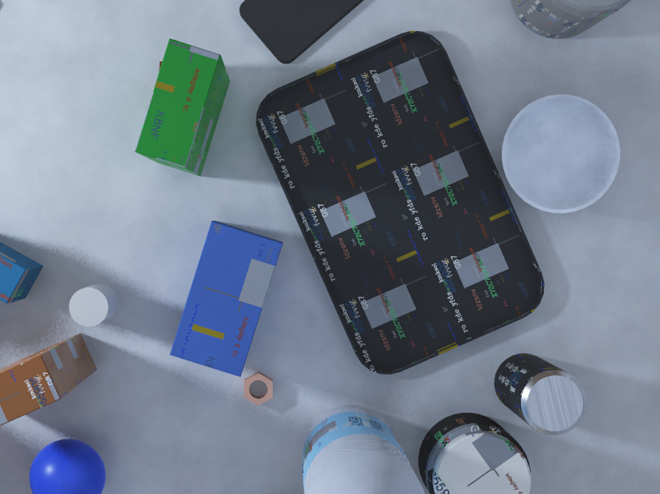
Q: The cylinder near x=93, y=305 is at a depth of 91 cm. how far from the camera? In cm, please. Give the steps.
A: Depth ~ 91.0 cm (given)
Answer: 91.0 cm
